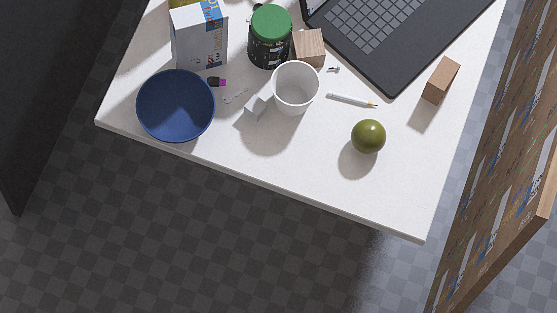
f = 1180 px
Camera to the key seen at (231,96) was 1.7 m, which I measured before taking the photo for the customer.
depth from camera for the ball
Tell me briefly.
The distance between the lens and the ball is 1.6 m.
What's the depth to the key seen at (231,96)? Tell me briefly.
Measured from the camera, the key seen at (231,96) is 1.7 m away.
